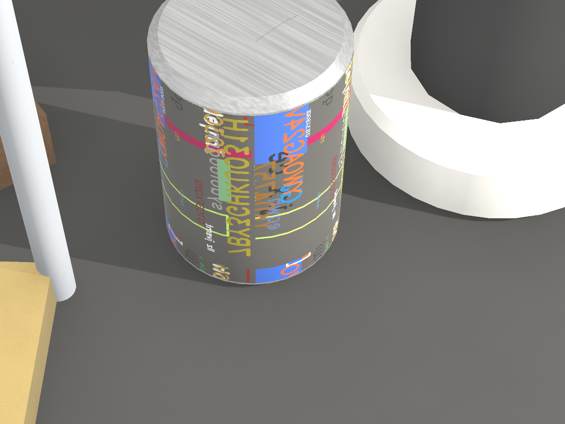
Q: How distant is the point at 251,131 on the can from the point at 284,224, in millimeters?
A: 57 mm
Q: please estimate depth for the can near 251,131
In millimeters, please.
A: 396 mm
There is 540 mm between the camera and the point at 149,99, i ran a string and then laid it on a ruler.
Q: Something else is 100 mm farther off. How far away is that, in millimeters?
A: 640 mm
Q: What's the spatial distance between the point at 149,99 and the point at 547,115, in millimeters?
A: 183 mm
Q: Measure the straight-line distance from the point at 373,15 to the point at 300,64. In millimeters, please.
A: 137 mm
